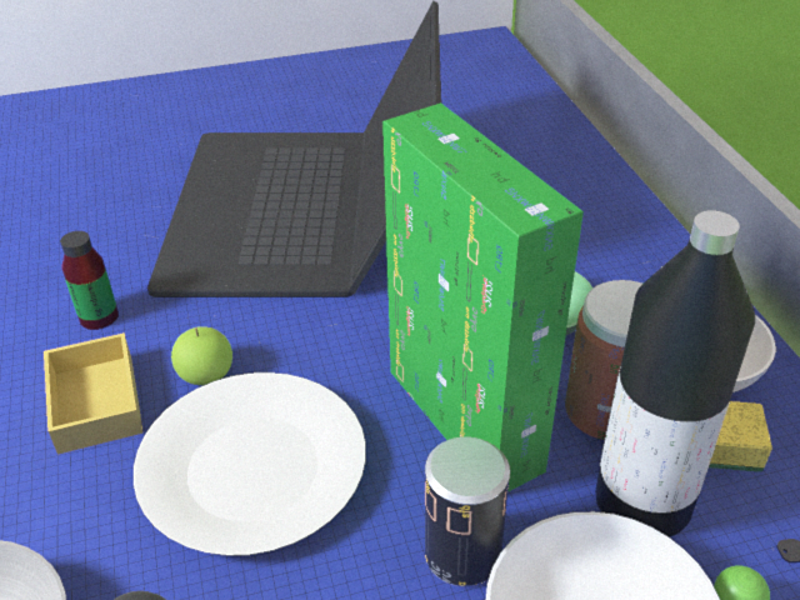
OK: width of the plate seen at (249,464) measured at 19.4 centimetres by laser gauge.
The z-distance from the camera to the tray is 85.4 centimetres.
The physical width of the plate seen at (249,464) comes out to 19.4 centimetres.
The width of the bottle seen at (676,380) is 7.7 centimetres.
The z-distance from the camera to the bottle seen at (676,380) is 61 centimetres.
